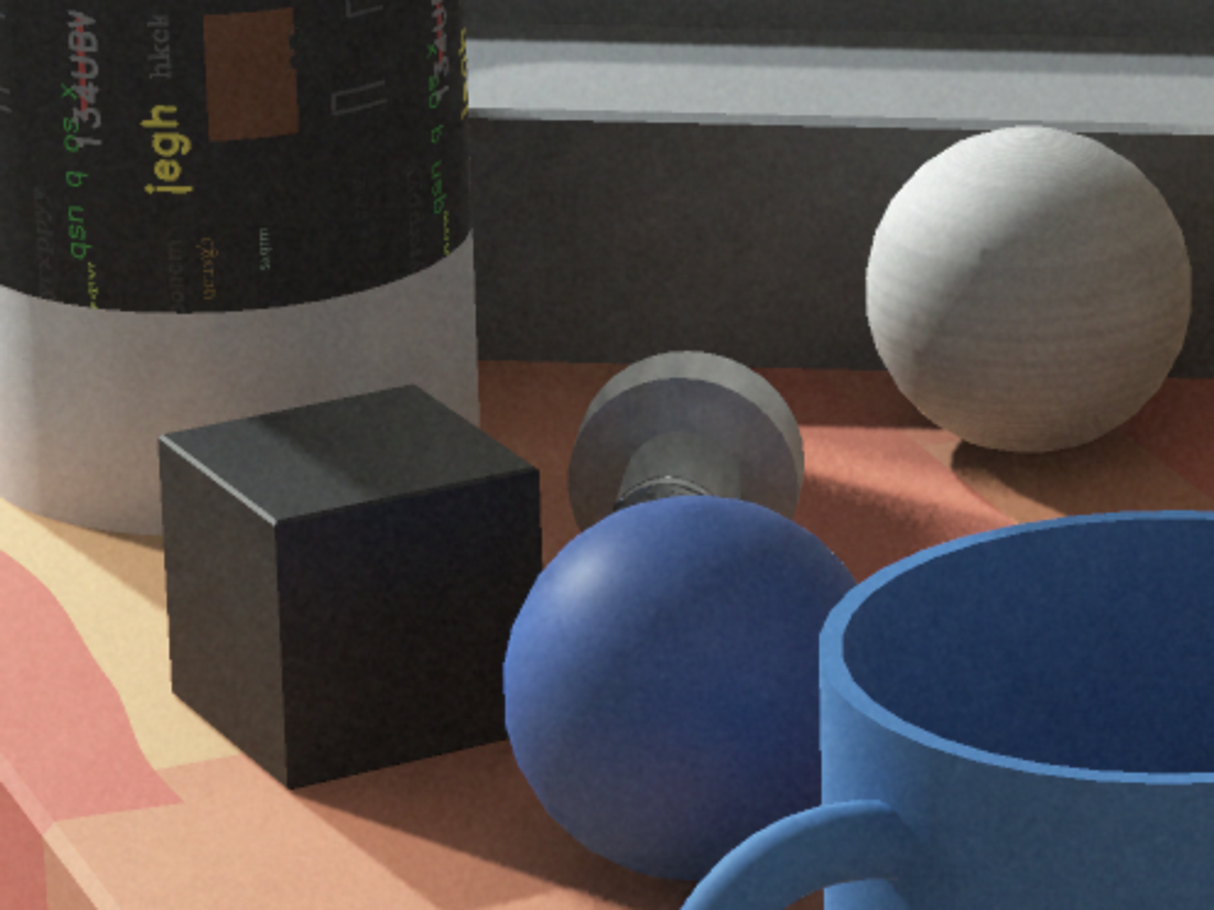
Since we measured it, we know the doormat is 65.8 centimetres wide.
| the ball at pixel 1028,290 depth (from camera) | 108.5 centimetres |
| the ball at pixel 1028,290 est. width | 5.5 centimetres |
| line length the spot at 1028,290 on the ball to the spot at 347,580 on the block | 15.6 centimetres |
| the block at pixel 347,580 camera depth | 97.5 centimetres |
